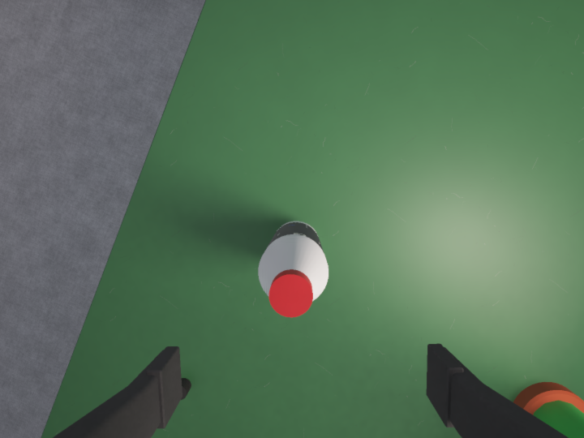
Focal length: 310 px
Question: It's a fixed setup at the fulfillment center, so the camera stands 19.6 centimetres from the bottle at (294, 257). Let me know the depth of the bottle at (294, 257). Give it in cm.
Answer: 19.6 centimetres

